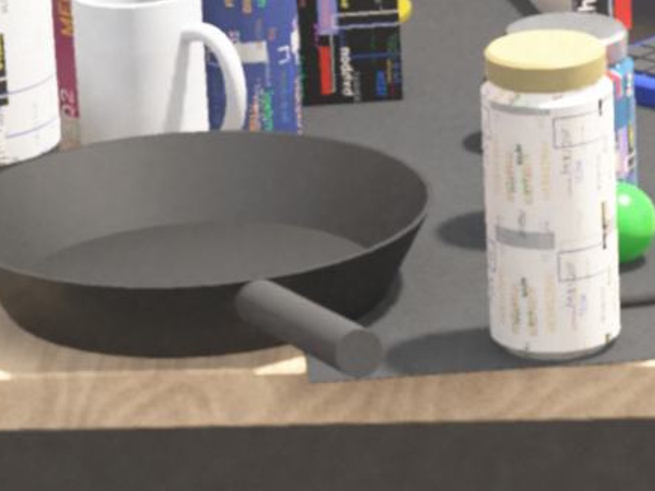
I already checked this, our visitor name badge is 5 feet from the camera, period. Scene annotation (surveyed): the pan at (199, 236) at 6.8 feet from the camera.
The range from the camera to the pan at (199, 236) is 6.8 feet.
